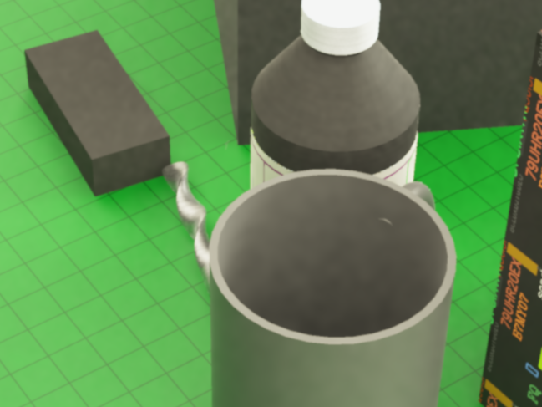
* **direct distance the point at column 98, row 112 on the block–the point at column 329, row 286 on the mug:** 17.5 centimeters
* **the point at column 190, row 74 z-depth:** 81.6 centimeters
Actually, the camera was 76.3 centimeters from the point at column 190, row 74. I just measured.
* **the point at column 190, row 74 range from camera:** 76.3 centimeters
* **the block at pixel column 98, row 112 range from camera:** 70.7 centimeters
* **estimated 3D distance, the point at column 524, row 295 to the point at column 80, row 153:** 23 centimeters
